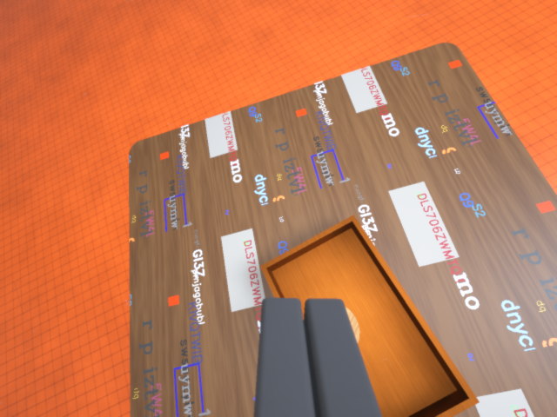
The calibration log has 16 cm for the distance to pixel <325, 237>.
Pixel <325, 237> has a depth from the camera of 16 cm.
